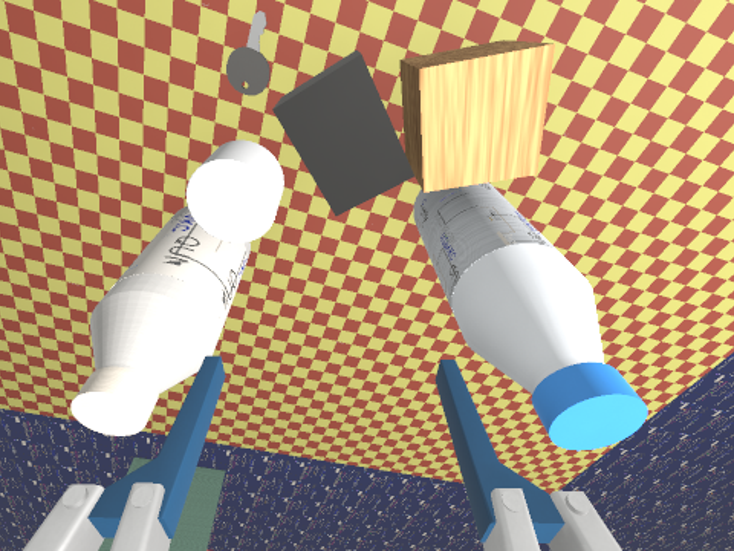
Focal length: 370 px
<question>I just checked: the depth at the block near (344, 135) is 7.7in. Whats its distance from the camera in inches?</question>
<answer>7.7in</answer>
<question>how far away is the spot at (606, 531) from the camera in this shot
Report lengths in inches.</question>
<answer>3.3in</answer>
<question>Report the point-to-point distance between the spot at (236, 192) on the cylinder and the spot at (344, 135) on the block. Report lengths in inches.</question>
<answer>2.7in</answer>
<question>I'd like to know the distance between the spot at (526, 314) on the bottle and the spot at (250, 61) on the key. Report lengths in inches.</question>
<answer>7.7in</answer>
